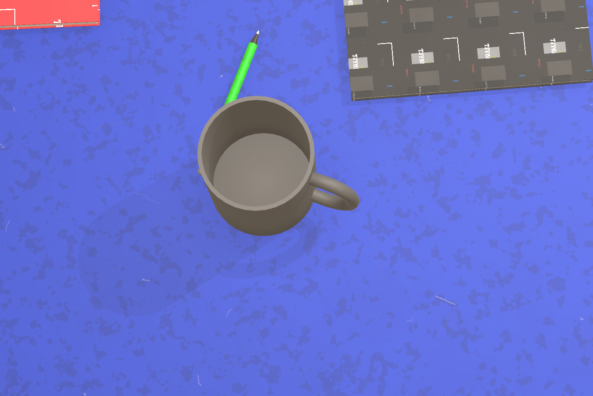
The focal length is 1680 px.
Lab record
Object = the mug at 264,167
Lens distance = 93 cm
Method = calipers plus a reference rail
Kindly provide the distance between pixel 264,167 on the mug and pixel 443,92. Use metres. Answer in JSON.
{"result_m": 0.11}

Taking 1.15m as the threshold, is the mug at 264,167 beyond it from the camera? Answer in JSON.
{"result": false}

